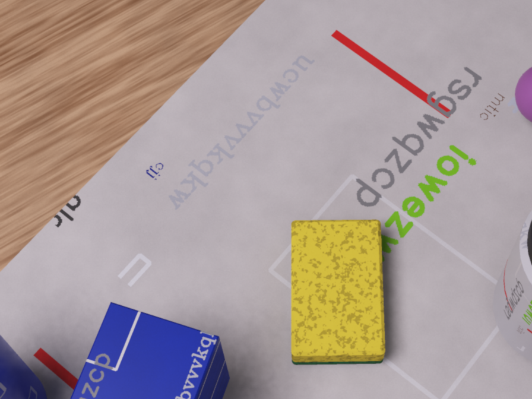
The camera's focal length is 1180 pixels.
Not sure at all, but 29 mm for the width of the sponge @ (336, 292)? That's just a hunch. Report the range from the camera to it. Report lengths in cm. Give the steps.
Physical size ≈ 5.7 cm
Edges: (291, 292), (382, 291)
Size in the image = √((382 − 291)² + (292 − 291)²) = 91 px
Distance from the camera = focal length × physical size / size in the image = 1180 × 5.7 / 91 = 73.9 cm
